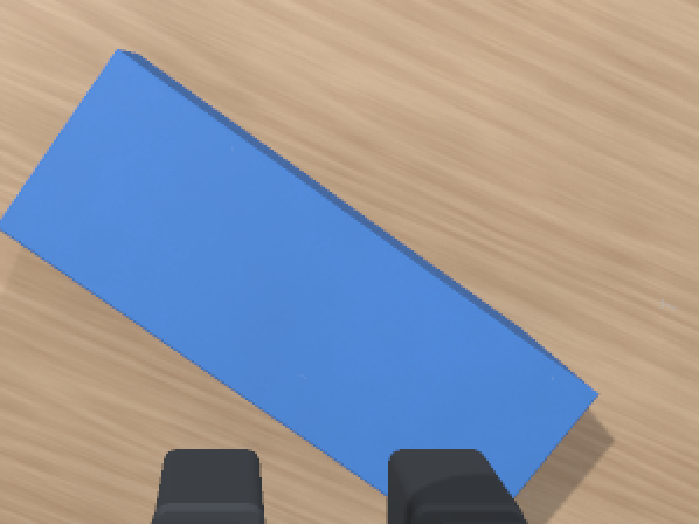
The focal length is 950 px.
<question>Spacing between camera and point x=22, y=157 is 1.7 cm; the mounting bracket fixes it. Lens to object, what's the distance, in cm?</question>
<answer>Roughly 25.6 cm. The 1.7 cm figure must have the wrong number or unit.</answer>
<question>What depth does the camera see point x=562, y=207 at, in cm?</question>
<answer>27.9 cm</answer>
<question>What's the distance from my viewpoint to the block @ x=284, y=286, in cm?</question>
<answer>21.5 cm</answer>
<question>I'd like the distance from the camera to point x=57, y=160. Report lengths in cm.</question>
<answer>20.3 cm</answer>
